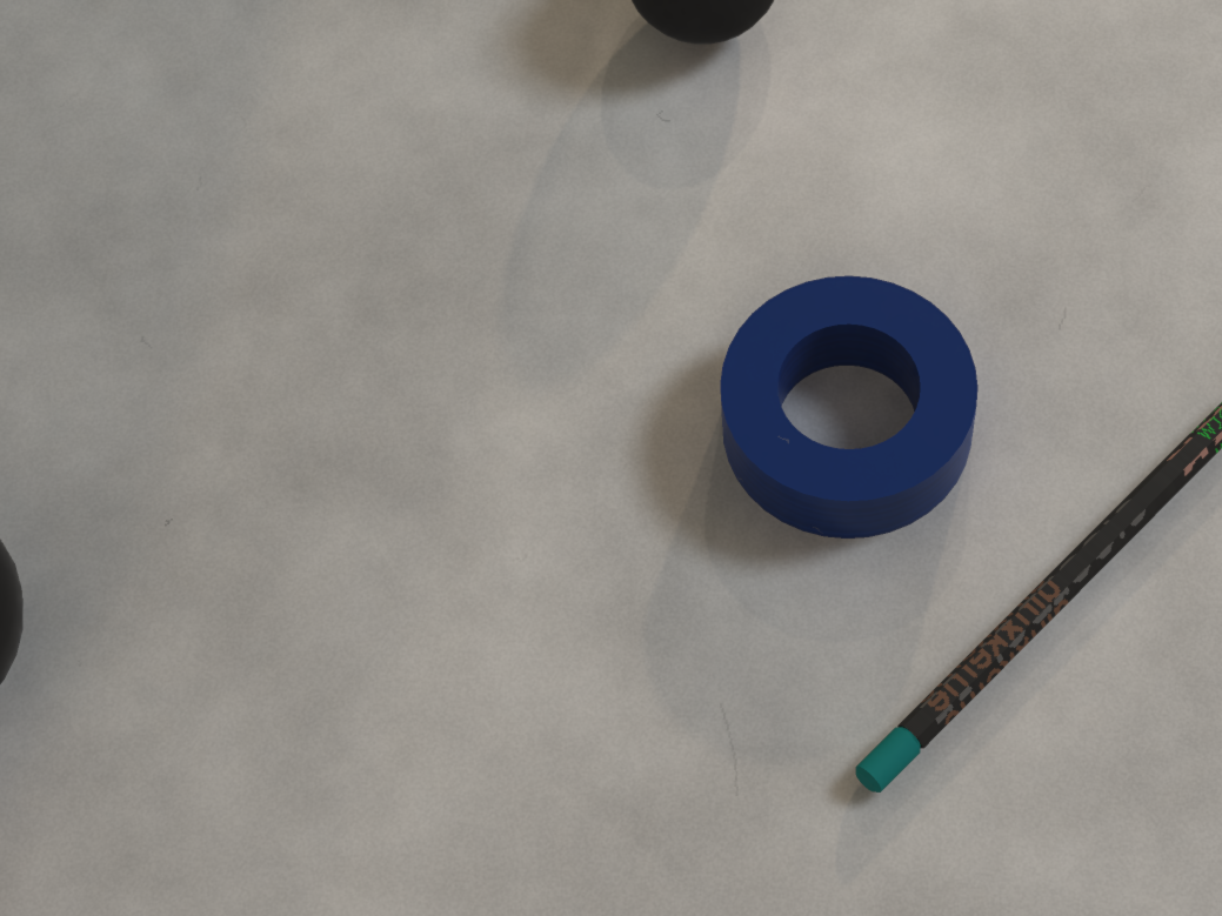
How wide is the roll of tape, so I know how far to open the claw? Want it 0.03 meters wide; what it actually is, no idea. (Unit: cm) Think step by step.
Depth ≈ 55.8 cm
Endpoints: (721, 394), (974, 419)
Span in pixels = √((974 - 721)² + (419 - 394)²) = 254 px
Focal length ≈ 2510 px
True span = depth × span in pixels / focal length = 55.8 × 254 / 2510 = 5.6 cm
